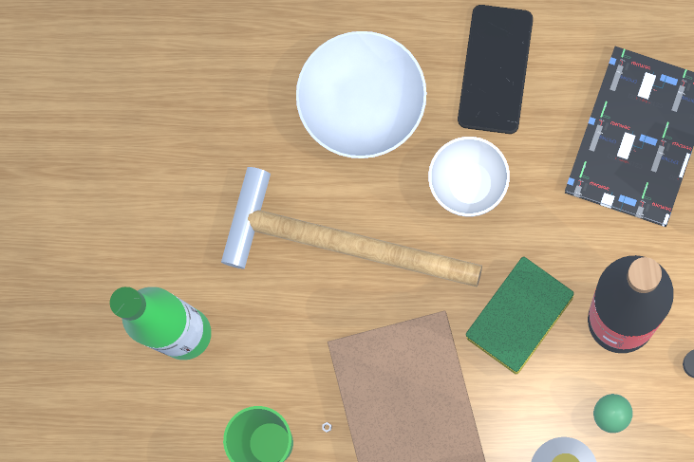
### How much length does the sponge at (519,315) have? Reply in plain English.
The longest visible dimension of the sponge at (519,315) is 0.11 meters.

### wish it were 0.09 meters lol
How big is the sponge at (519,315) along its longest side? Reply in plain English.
The longest visible dimension of the sponge at (519,315) is 0.11 meters.

